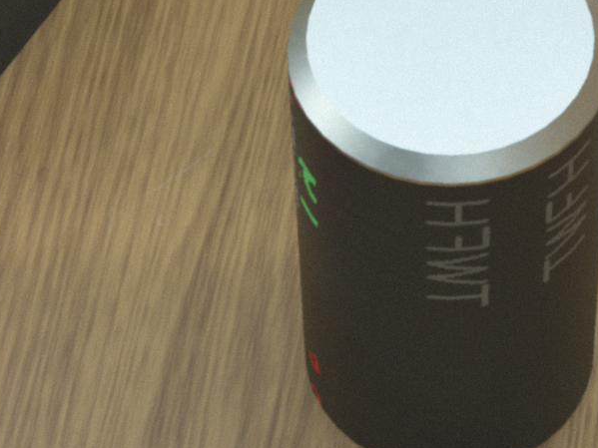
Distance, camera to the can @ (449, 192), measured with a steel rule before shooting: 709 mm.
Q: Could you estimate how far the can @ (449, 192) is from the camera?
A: 709 mm
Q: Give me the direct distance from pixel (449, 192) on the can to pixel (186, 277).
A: About 142 mm
